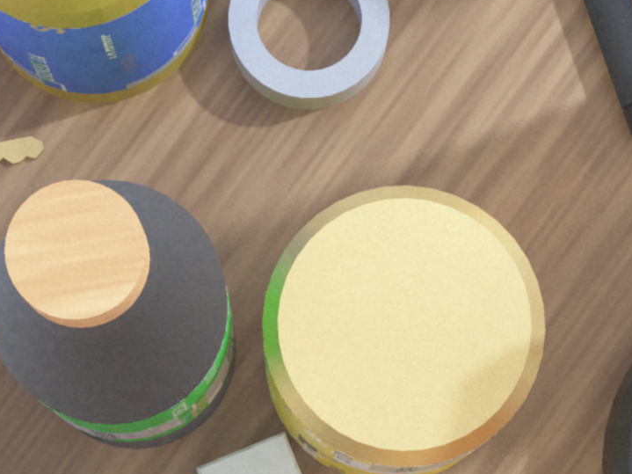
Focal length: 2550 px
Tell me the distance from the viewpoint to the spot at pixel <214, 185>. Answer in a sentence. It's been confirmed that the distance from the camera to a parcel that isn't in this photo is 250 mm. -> Its depth is about 779 mm.
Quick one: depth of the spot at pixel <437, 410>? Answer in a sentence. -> The depth is 660 mm.
